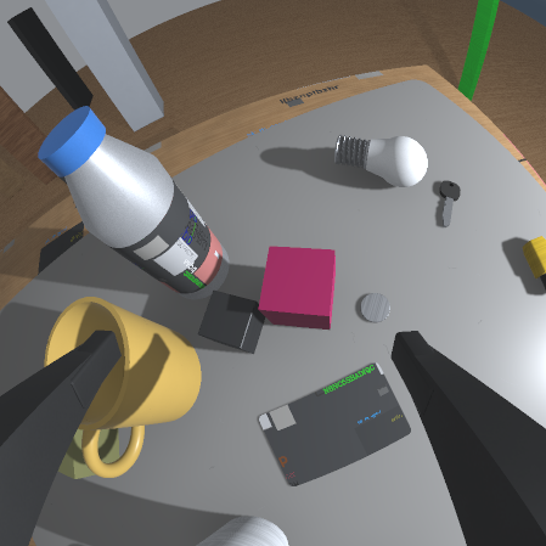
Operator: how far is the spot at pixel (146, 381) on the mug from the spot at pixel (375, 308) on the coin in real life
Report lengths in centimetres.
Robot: About 15 cm
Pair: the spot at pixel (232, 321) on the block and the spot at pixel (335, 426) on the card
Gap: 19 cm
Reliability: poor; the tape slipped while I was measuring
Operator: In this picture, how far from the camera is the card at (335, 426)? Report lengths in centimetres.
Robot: About 16 cm
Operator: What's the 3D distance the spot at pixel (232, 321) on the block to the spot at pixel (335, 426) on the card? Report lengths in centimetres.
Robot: About 9 cm
